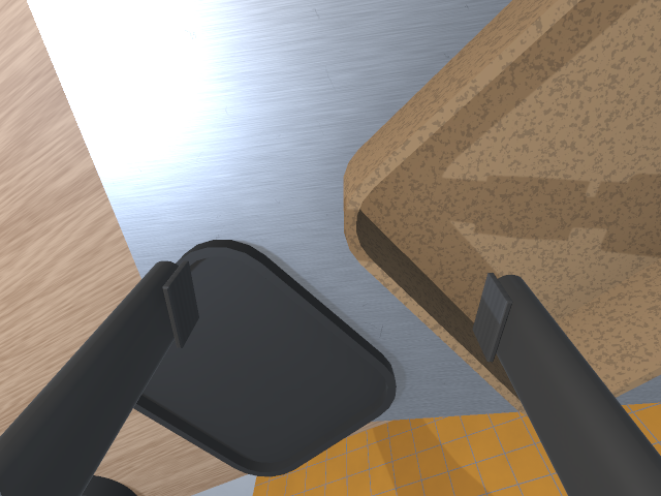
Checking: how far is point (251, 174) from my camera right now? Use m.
approx. 0.224 meters
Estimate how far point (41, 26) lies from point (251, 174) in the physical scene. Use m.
approx. 0.131 meters
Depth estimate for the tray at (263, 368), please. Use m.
approx. 0.291 meters
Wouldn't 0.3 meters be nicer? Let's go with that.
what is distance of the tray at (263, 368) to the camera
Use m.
approx. 0.291 meters
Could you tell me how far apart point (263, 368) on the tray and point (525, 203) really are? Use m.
approx. 0.224 meters
